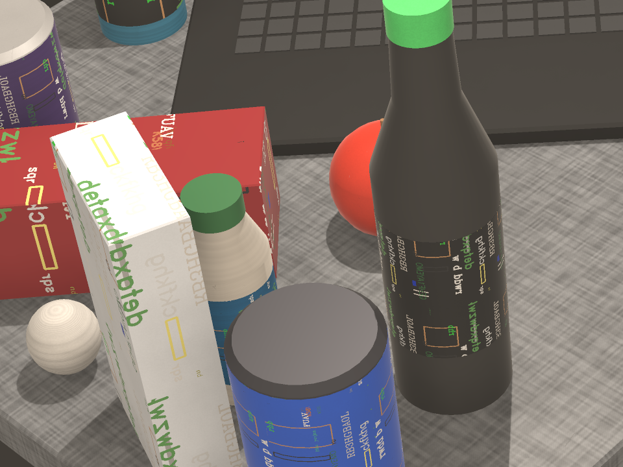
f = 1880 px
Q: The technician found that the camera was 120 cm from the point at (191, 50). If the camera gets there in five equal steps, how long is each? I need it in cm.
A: 24 cm.
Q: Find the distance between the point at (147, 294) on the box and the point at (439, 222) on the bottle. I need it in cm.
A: 13.9 cm.
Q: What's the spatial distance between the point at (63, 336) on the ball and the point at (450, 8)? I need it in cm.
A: 29 cm.
